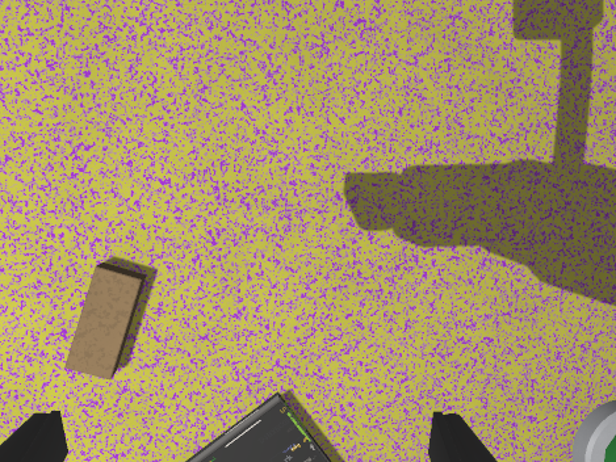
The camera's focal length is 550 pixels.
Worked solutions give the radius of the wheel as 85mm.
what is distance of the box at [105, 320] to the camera Approximately 393mm.
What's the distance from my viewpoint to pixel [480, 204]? Approximately 461mm.
